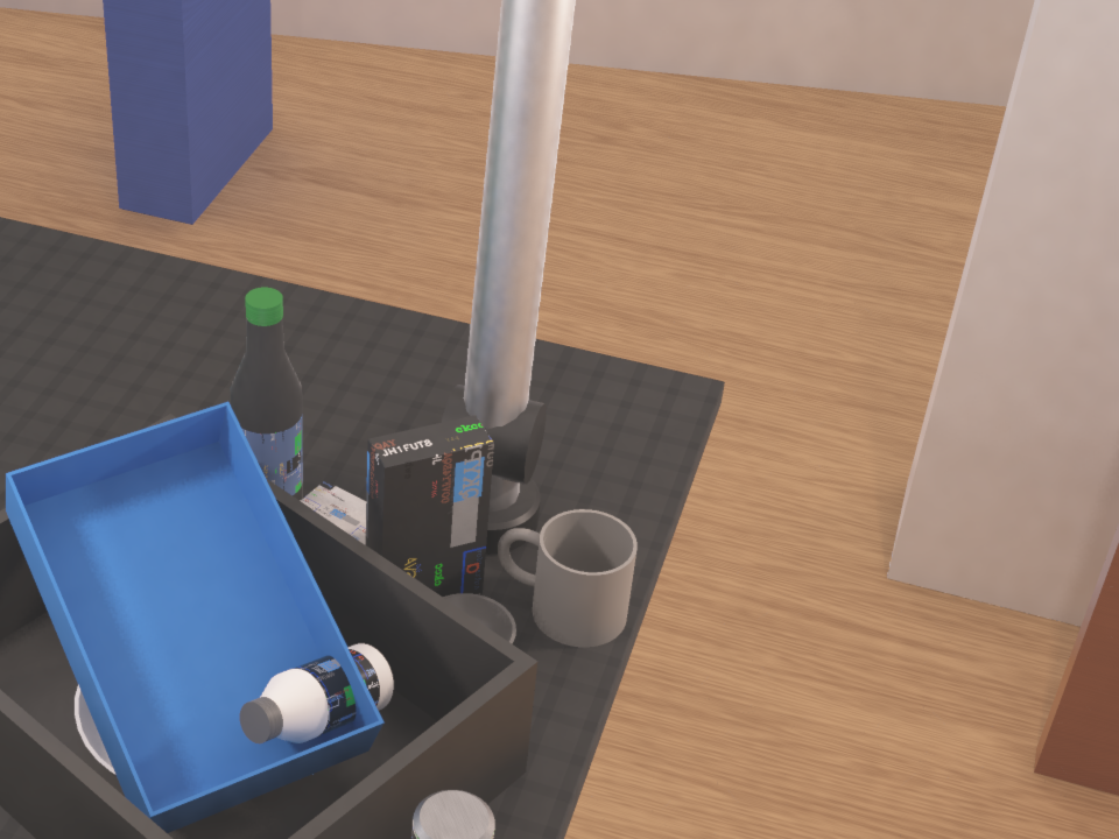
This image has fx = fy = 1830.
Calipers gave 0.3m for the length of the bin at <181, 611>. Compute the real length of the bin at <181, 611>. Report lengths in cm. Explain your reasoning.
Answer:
True size ≈ 30.0 cm (given)
So the length is 30.0 cm.
